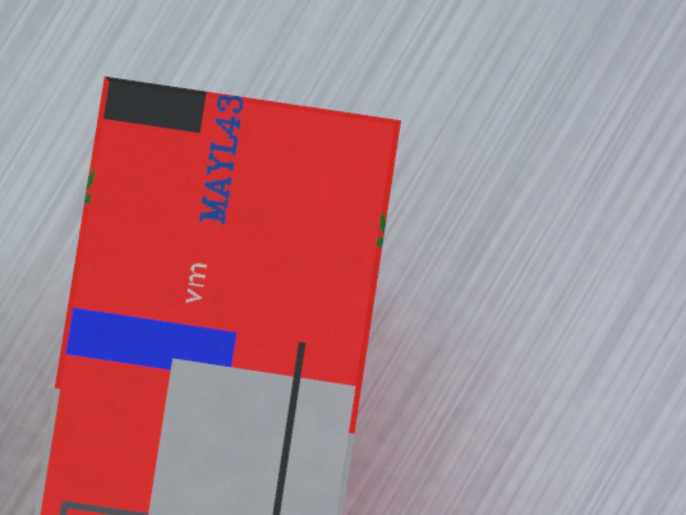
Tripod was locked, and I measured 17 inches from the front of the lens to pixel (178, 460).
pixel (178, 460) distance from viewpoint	17 inches
